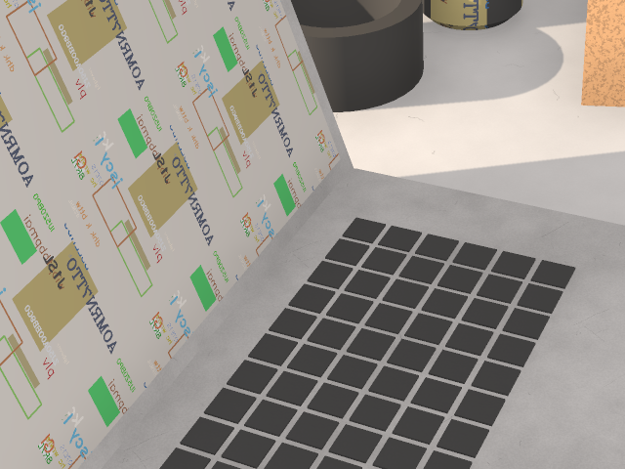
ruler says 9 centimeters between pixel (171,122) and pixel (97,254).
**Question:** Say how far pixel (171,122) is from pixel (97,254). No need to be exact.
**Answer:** 9 centimeters

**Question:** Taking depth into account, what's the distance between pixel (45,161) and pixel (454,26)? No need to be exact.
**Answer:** 47 centimeters

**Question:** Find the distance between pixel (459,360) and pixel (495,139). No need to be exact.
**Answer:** 24 centimeters

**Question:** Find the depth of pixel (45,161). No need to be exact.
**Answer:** 60 centimeters

